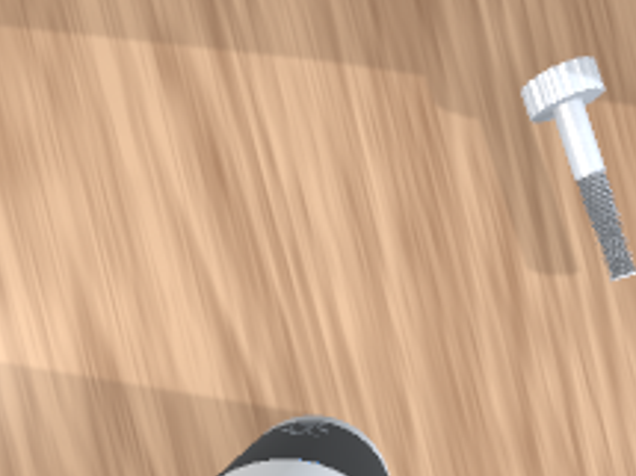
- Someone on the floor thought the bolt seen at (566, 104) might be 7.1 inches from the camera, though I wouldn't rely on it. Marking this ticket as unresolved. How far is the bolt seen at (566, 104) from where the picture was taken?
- 8 inches
